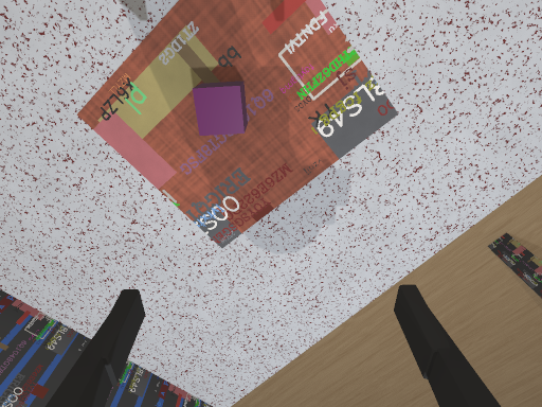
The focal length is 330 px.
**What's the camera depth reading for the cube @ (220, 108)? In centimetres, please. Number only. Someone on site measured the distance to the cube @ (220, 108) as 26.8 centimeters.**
26.8

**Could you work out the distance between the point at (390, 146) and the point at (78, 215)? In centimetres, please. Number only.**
32.7

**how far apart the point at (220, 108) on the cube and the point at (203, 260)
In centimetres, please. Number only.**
18.2

